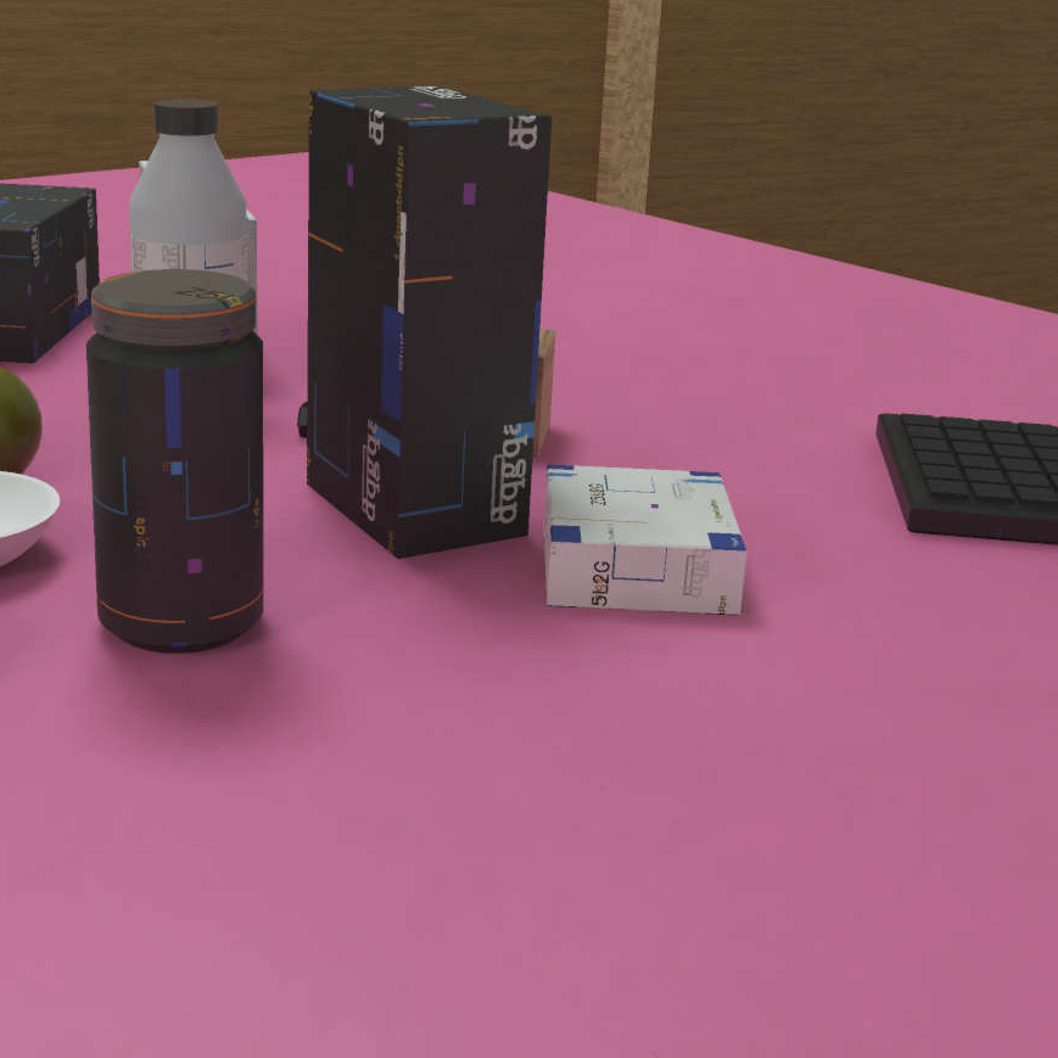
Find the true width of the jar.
approx. 5.8 centimeters

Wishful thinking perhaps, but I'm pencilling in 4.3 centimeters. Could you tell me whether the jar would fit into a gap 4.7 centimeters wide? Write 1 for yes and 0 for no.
0

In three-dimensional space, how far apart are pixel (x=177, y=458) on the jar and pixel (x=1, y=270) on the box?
approx. 38 centimeters

